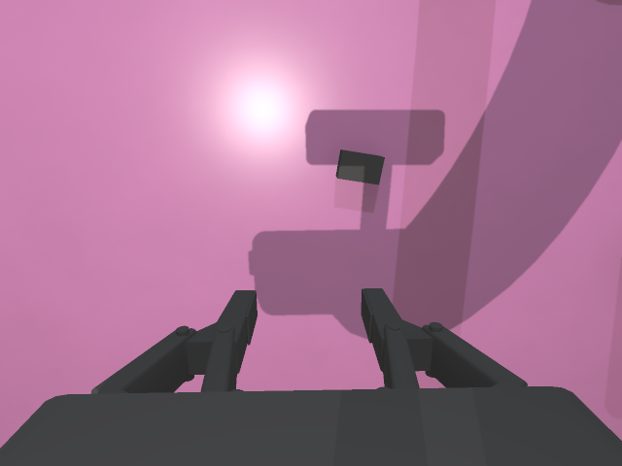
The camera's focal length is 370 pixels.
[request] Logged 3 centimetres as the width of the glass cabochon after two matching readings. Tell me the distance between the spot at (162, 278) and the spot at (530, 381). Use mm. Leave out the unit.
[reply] 367
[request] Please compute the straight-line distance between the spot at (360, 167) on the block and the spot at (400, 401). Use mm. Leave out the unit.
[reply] 227
